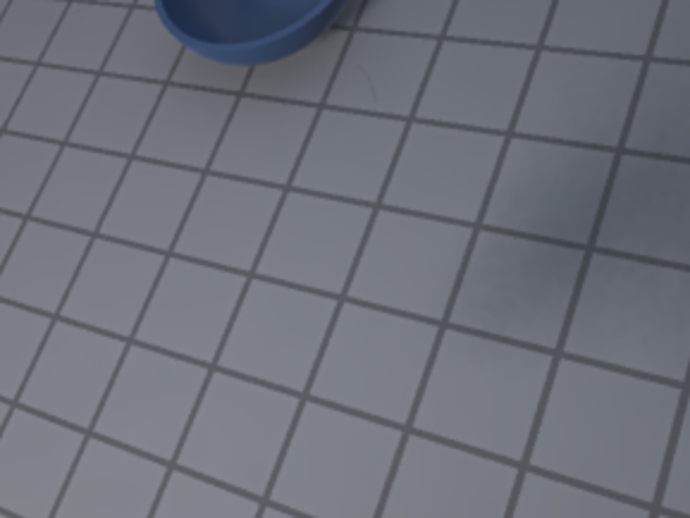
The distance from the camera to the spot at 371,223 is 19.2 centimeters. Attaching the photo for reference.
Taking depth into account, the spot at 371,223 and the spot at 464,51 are 6.2 centimeters apart.
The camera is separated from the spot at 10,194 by 23.4 centimeters.
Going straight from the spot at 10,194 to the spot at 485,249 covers 16.7 centimeters.
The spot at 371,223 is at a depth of 19.2 centimeters.
